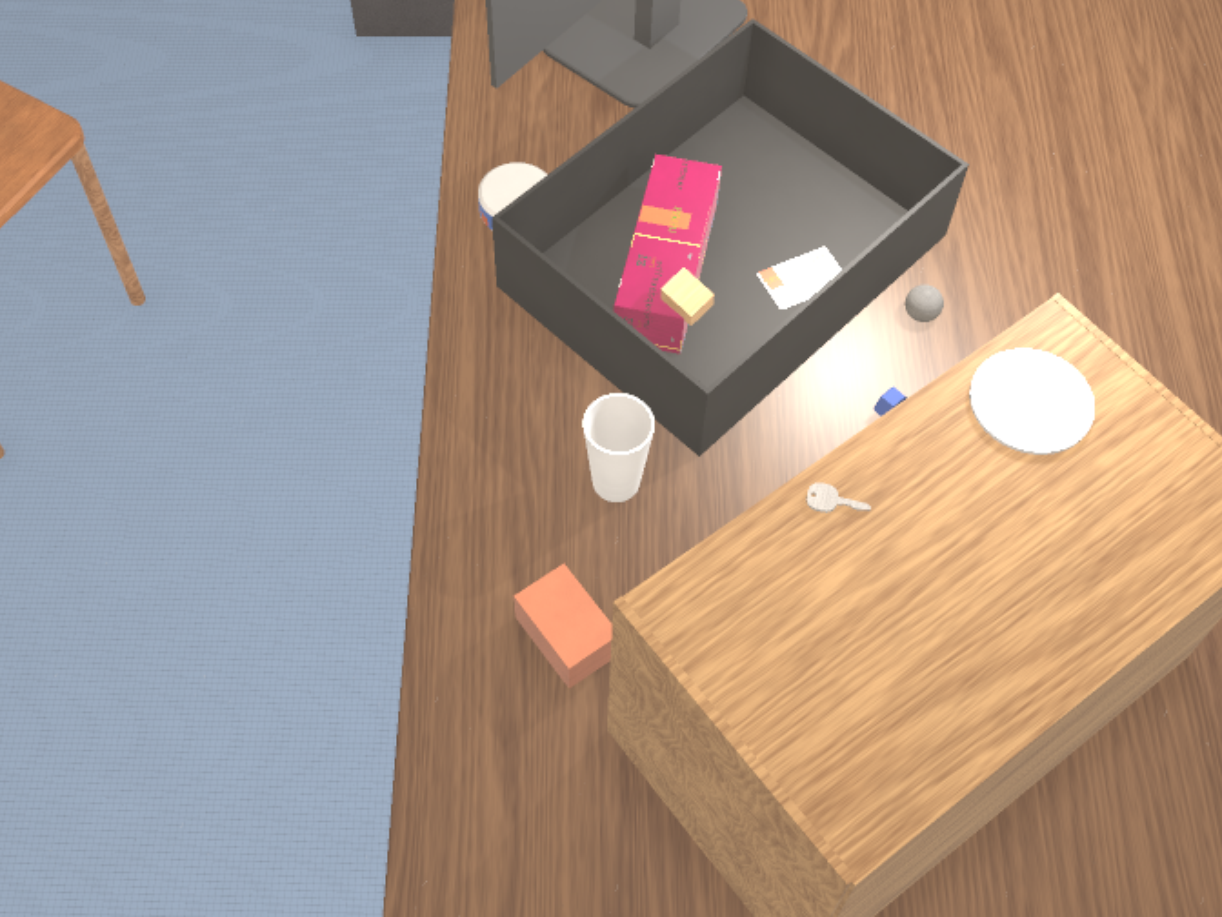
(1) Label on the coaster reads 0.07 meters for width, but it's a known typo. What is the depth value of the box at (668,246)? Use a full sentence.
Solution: The camera sees the box at (668,246) at a depth of 1.63 meters.
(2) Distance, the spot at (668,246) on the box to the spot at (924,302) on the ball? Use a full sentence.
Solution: Taking depth into account, the spot at (668,246) on the box and the spot at (924,302) on the ball are 0.27 meters apart.
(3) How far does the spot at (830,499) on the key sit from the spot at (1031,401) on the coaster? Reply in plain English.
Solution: Straight-line distance, the spot at (1031,401) on the coaster to the spot at (830,499) on the key: 0.19 meters.
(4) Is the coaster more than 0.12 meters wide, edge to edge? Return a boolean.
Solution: False
